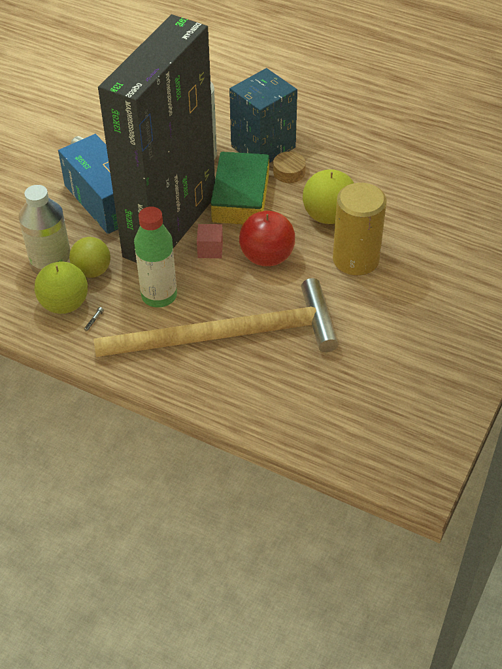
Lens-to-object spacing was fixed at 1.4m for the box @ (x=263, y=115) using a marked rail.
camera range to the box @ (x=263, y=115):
1.4m
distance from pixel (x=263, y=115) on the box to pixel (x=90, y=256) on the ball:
0.3m
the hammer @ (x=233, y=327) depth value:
1.26m
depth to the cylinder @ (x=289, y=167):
1.44m
